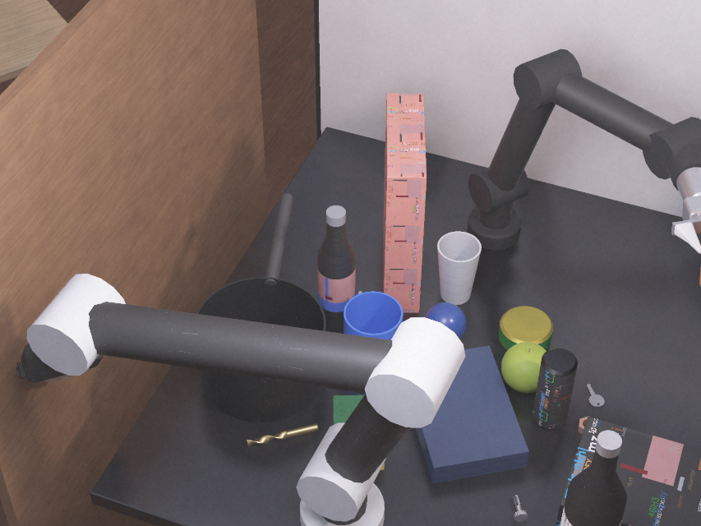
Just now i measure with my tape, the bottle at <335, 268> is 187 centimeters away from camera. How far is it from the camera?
187 centimeters

